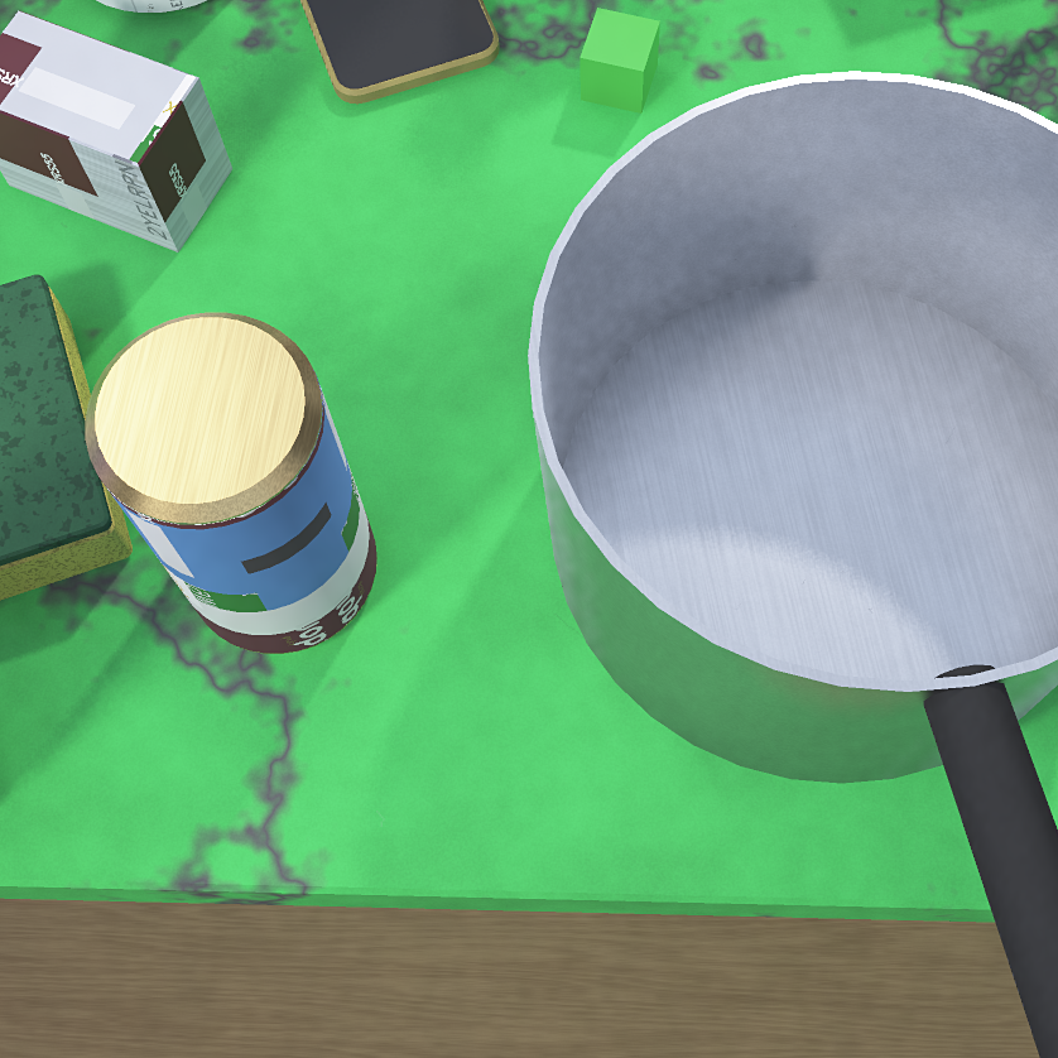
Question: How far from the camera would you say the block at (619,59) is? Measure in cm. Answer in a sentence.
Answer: The z-distance from the camera to the block at (619,59) is 58 centimeters.

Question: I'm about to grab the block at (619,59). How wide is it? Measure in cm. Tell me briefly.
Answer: The block at (619,59) has a width of 3 centimeters.

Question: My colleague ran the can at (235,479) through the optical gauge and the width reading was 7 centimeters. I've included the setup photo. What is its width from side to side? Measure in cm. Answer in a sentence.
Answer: The span of the can at (235,479) from edge to edge is 7 centimeters.

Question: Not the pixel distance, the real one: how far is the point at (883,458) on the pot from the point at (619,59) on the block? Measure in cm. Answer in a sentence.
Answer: The vector from the point at (883,458) on the pot to the point at (619,59) on the block has a length of 20 centimeters.

